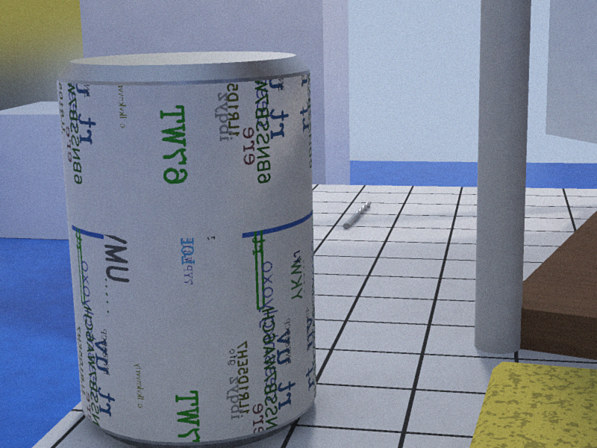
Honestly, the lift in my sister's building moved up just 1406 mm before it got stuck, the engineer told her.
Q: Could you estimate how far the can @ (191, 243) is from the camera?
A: about 262 mm
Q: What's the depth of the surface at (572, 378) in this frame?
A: about 234 mm
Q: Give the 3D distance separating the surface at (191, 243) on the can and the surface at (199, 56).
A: about 63 mm
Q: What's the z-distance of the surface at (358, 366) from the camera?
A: about 343 mm
